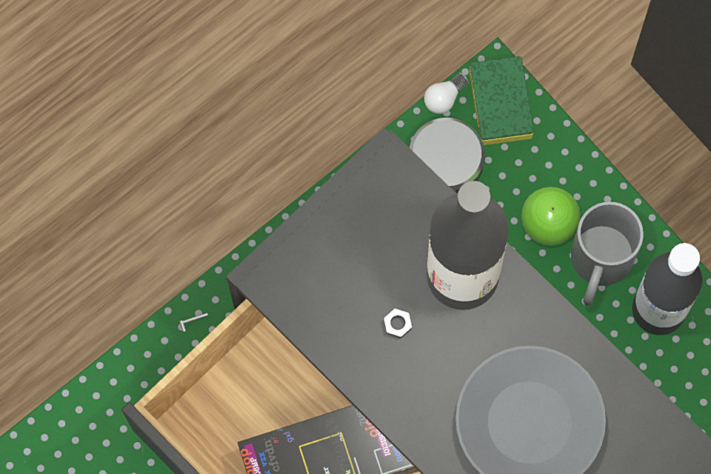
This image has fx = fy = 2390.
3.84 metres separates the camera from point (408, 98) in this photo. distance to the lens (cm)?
384
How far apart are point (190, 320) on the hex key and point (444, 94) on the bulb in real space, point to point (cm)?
42
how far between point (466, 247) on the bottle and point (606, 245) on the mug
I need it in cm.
46
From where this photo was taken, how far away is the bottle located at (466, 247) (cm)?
255
